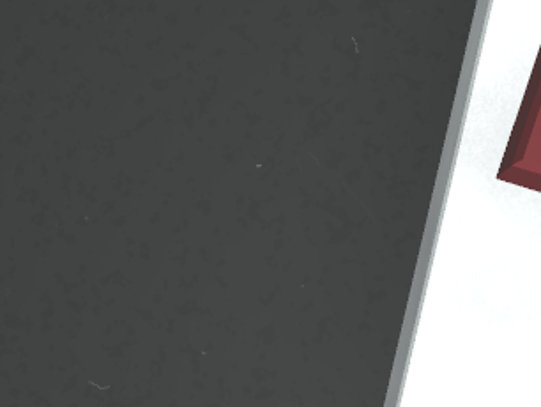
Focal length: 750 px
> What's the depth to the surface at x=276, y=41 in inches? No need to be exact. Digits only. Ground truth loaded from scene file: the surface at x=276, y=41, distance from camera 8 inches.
8
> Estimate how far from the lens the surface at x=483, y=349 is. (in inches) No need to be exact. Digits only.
6
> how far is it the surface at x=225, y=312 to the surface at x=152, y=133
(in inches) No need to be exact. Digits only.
2
